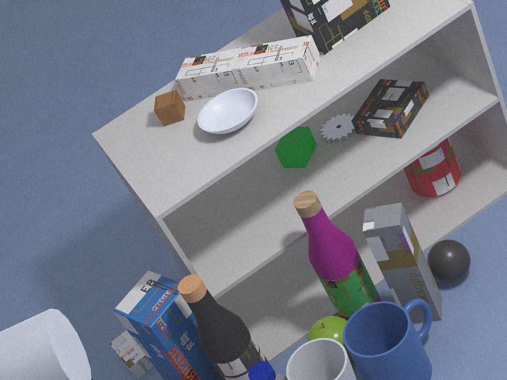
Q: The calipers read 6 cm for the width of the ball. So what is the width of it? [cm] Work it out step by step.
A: Physical size ≈ 6.0 cm (given)
No estimate is needed, so the answer is 6.0 cm.
